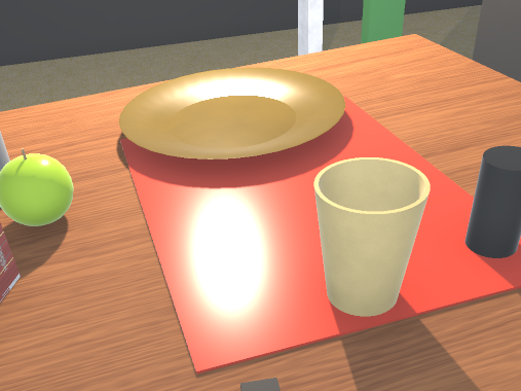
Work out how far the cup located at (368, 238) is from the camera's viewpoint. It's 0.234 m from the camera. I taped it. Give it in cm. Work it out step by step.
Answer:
Distance from the camera = 23.4 cm (as stated)
Answer: 23.4 cm
